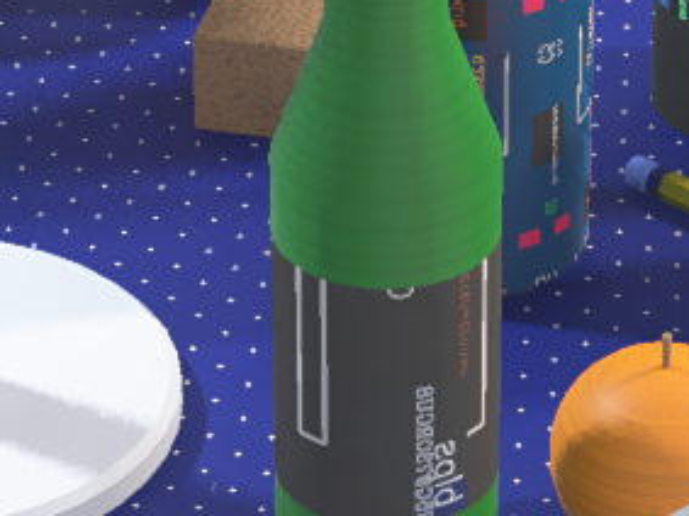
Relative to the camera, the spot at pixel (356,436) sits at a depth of 1.31 metres.
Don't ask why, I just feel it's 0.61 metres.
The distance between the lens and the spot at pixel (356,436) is 1.31 metres.
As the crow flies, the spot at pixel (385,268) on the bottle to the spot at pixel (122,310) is 0.19 metres.
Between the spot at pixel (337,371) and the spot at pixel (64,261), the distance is 0.2 metres.
